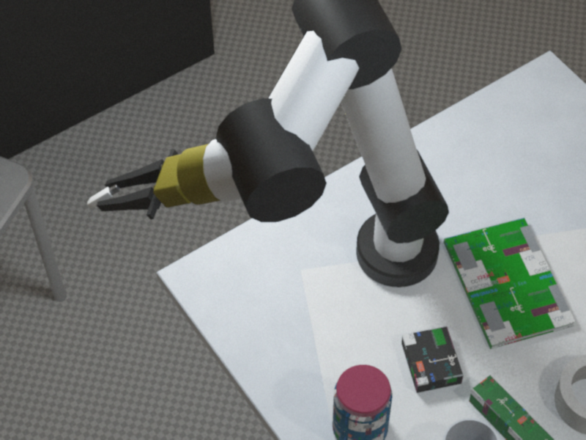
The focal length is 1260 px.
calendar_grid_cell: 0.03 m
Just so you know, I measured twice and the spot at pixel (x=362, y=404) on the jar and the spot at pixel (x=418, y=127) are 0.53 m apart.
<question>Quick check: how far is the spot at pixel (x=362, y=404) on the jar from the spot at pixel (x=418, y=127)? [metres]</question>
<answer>0.53 m</answer>
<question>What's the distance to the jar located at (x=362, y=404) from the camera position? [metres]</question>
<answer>about 1.51 m</answer>
